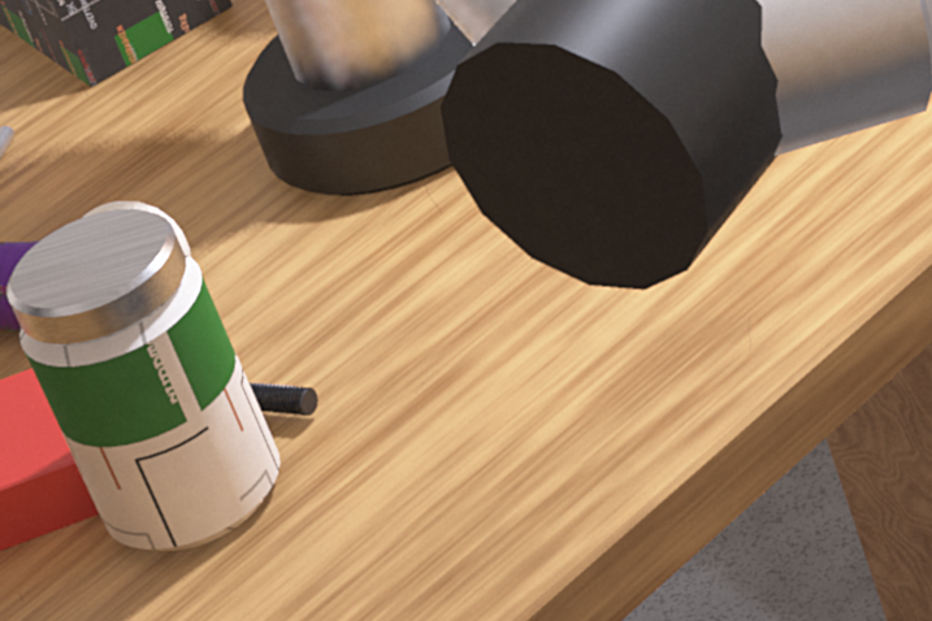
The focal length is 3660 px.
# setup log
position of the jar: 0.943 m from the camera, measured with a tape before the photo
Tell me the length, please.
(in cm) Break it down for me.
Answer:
Depth ≈ 94.3 cm (from the question)
Endpoints: (71, 224), (217, 537)
Size in the image = √((217 - 71)² + (537 - 224)²) = 345 px
Physical size = depth · size in the image / focal length = 94.3 · 345 / 3660 = 8.9 cm
